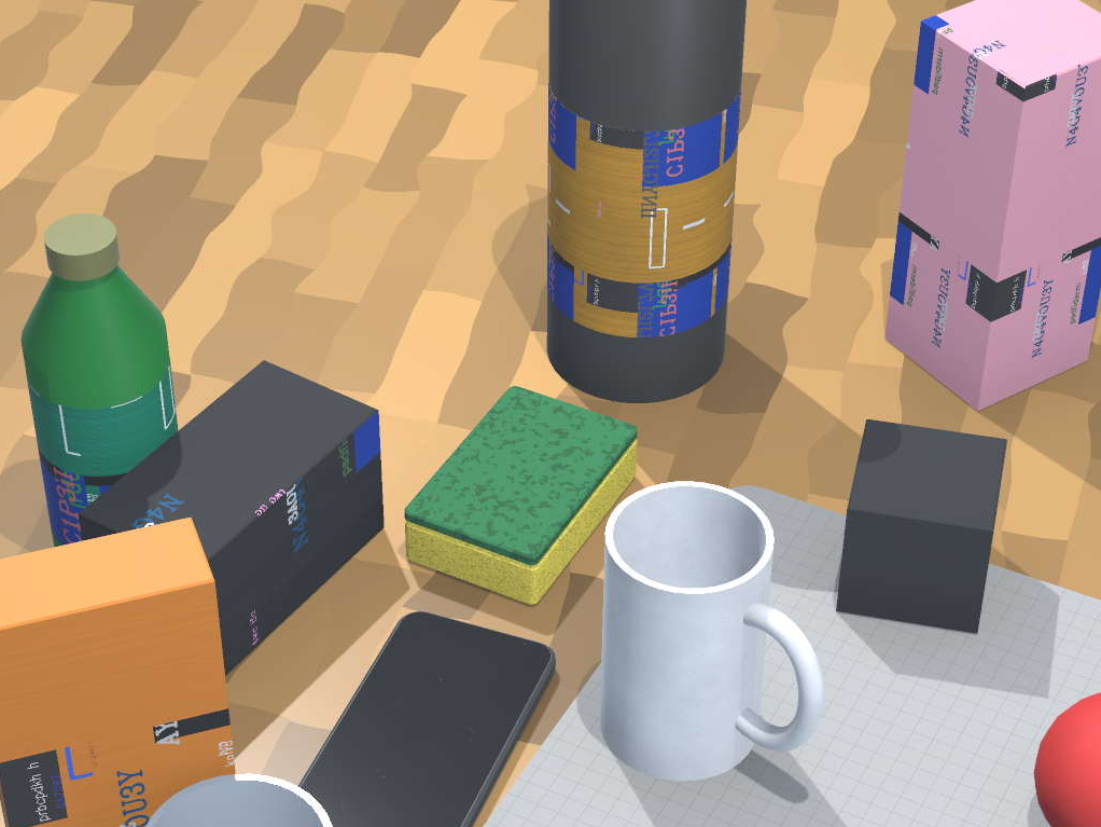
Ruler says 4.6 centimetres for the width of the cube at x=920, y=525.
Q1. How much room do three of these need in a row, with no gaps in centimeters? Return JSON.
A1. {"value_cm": 13.8}

